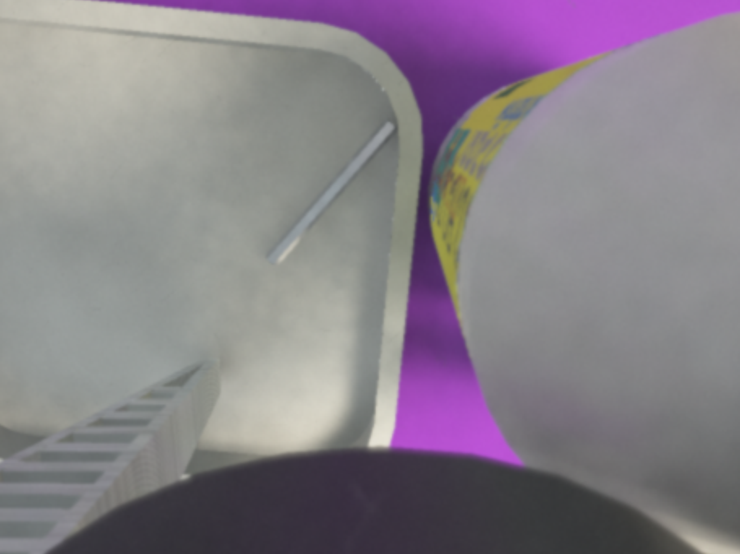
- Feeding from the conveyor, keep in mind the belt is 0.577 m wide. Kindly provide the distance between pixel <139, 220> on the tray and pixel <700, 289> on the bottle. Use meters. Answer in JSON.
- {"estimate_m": 0.139}
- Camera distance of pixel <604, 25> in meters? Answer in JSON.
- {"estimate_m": 0.139}
